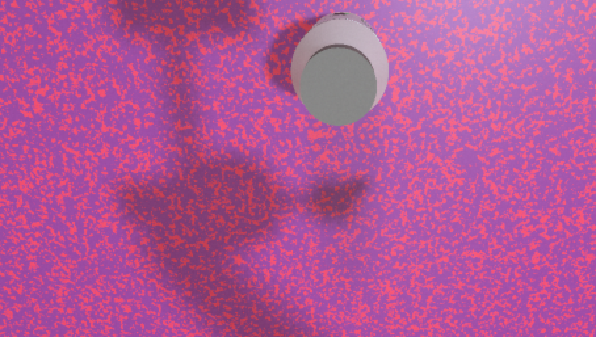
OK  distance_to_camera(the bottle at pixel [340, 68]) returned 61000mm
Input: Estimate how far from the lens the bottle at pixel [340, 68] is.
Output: 61000mm can't be right. It looks like about 195mm.
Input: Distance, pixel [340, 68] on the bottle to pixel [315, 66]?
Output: 10mm.
